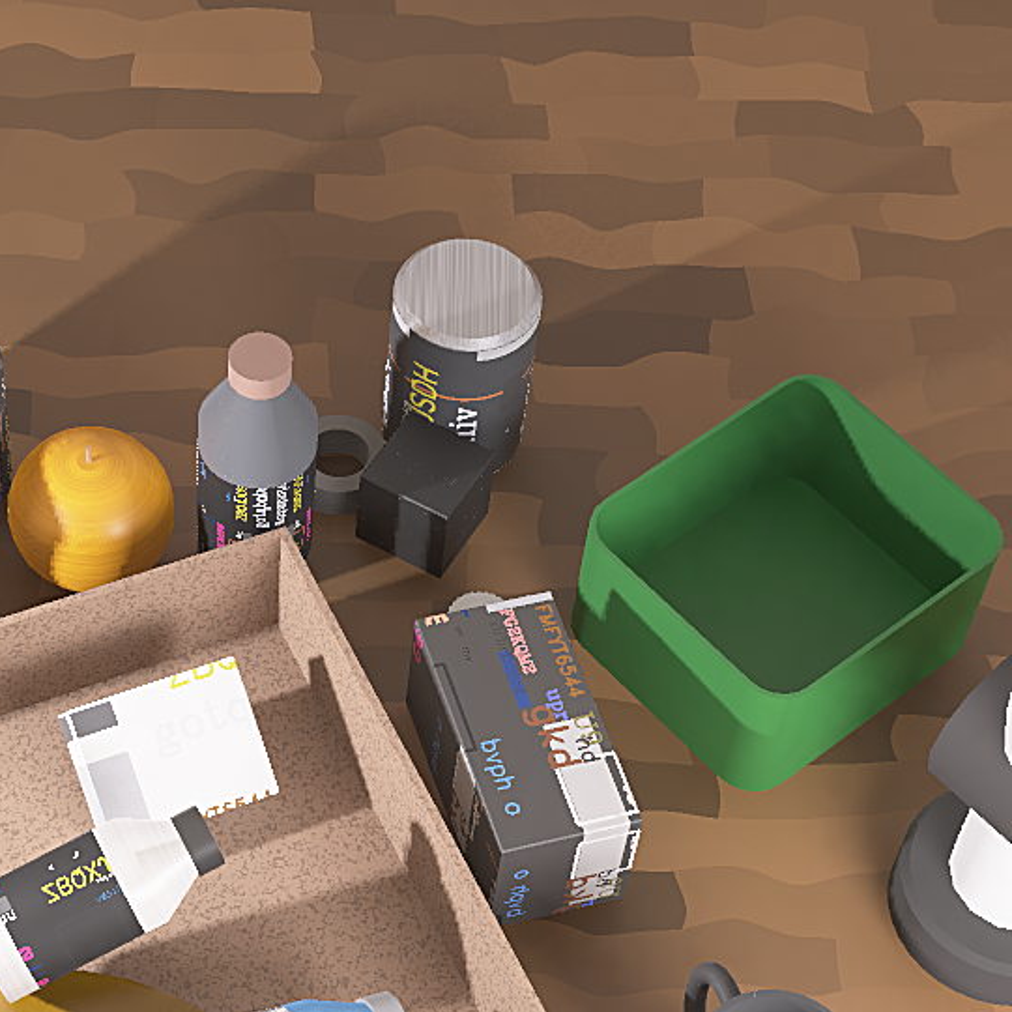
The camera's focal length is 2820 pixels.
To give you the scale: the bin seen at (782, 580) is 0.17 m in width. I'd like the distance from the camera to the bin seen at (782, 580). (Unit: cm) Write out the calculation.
Real size = 17.0 cm (given)
Opposite edges: (627, 689), (935, 464)
Size in the image = √((935 − 627)² + (689 − 464)²) = 381 px
Depth = focal length × real size / size in the image = 2820 × 17.0 / 381 = 125.8 cm
